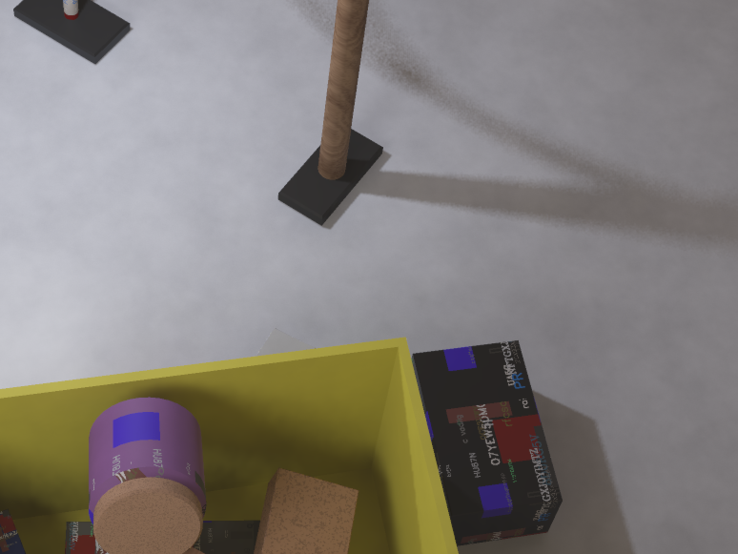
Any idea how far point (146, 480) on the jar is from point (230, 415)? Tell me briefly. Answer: Roughly 168 mm in a straight line.
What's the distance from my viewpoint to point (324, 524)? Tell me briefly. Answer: Depth: 1288 mm.
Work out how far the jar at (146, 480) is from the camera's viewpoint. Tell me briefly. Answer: I'd estimate 1136 mm.
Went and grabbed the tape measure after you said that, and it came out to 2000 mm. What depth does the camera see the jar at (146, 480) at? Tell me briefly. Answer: Depth: 2000 mm.
